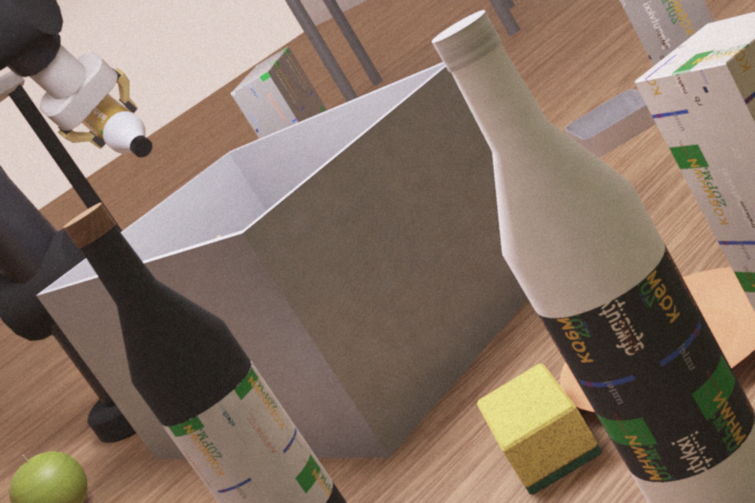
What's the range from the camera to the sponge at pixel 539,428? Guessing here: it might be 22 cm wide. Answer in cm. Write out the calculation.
True span ≈ 5.6 cm
Edges: (501, 449), (575, 405)
Span in pixels = √((575 - 501)² + (449 - 405)²) = 86 px
Focal length ≈ 1090 px
Depth = focal length × true span / span in pixels = 1090 × 5.6 / 86 = 71.0 cm
